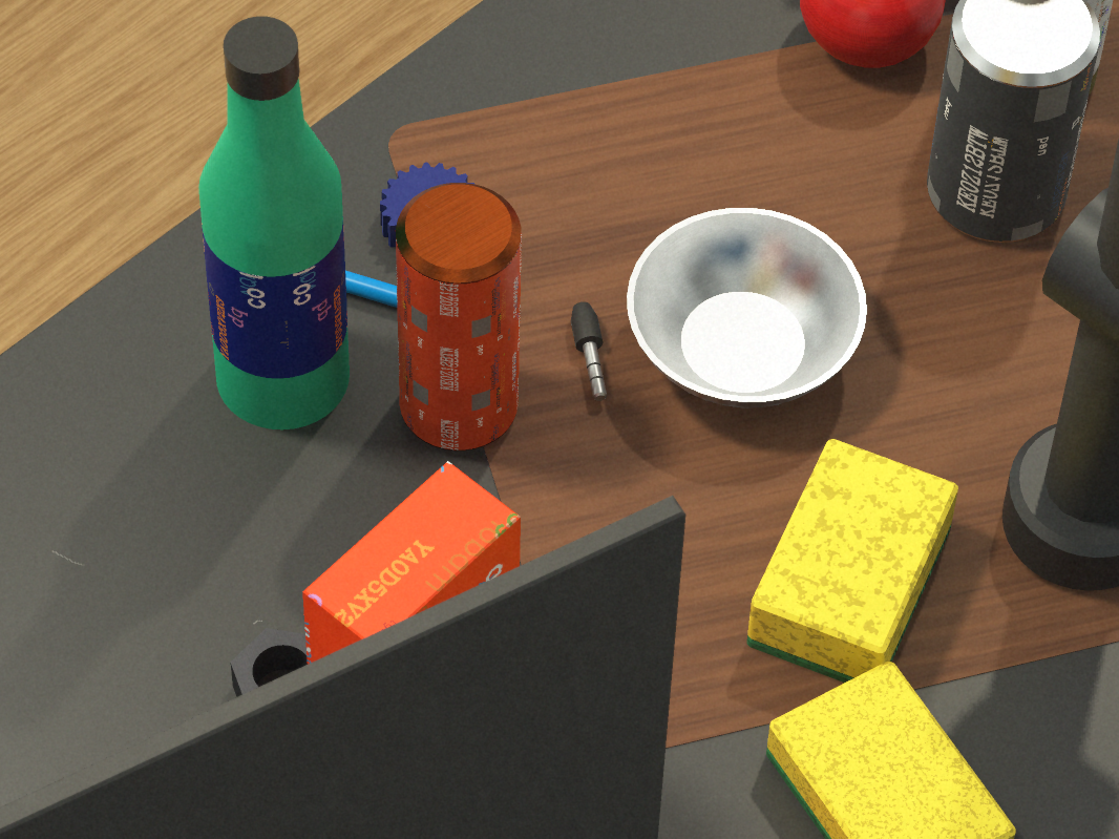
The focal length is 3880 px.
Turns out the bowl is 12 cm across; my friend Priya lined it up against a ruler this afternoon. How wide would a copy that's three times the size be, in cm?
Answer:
That would be 36 cm.
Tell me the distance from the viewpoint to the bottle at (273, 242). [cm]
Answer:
It's 181 cm away.
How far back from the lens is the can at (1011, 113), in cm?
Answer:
That's 193 cm.
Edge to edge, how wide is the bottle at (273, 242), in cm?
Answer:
7 cm wide.
